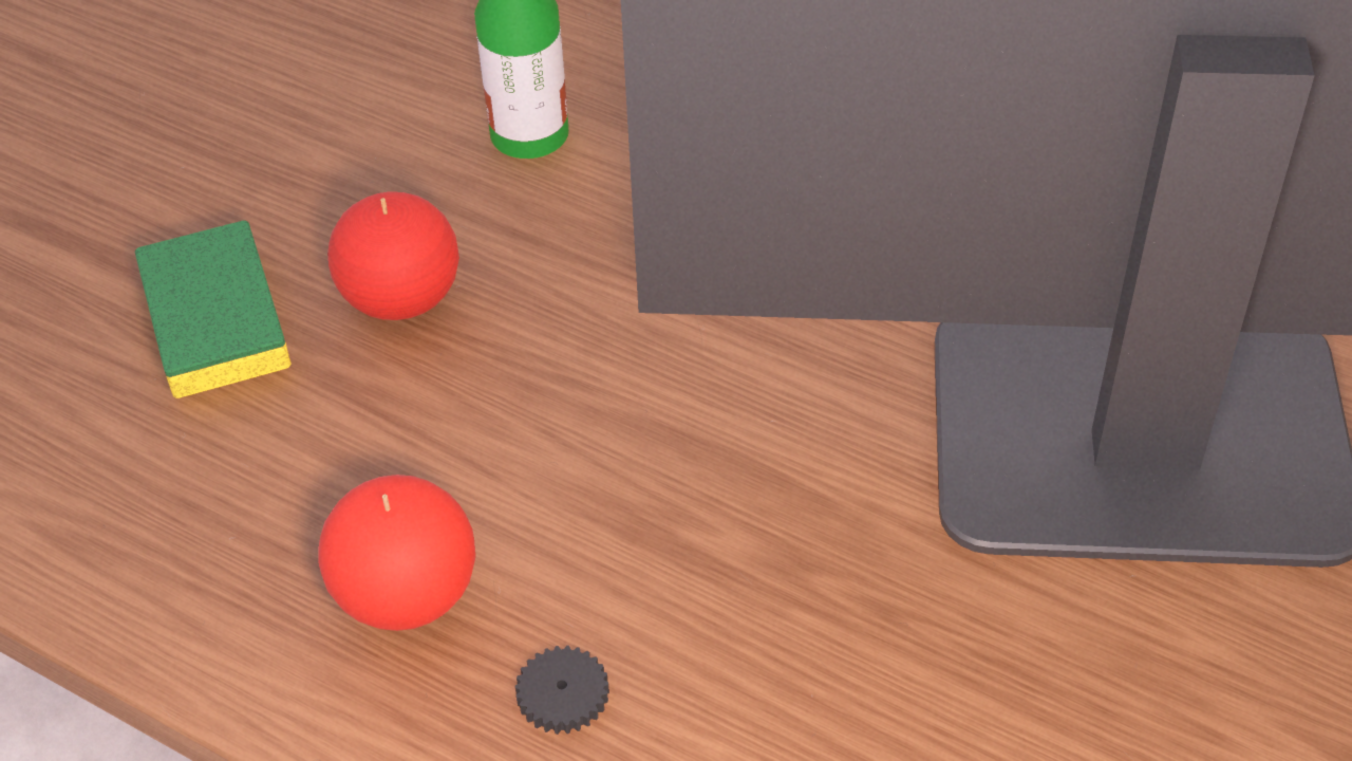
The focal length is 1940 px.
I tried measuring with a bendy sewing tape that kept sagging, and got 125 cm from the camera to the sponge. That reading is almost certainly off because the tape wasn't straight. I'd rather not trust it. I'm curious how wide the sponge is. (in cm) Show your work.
Distance from the camera ≈ 110.1 cm
Edge pixels: (152, 324), (269, 292)
Apparent size = √((269 - 152)² + (324 - 292)²) = 121 px
Physical size = distance from the camera · apparent size / focal length = 110.1 · 121 / 1940 = 6.9 cm
